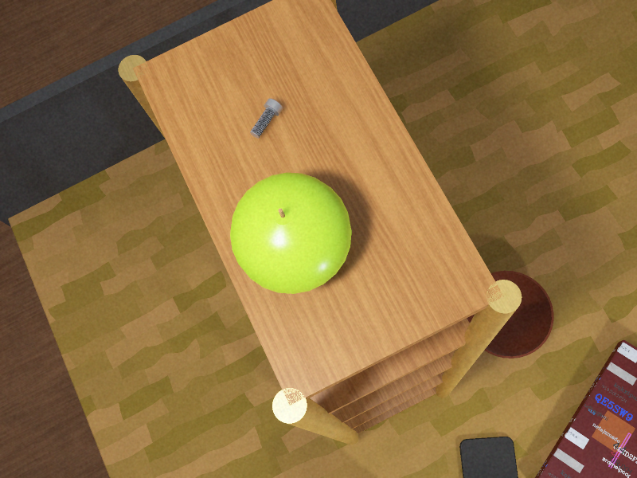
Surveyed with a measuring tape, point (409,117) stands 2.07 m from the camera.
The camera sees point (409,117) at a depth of 2.07 m.
